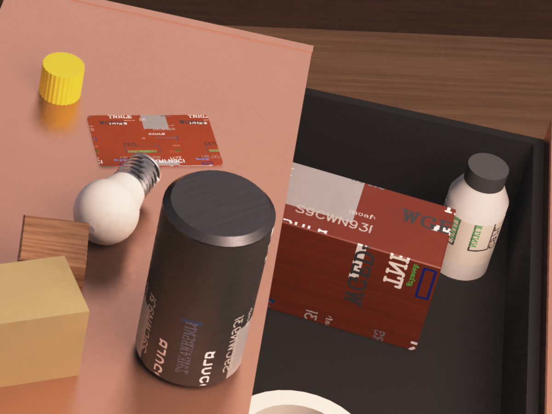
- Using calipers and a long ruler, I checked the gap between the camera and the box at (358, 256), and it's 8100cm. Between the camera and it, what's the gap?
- 8100cm can't be right. It looks like about 140.9cm.
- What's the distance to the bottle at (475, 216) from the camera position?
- 147.8cm.
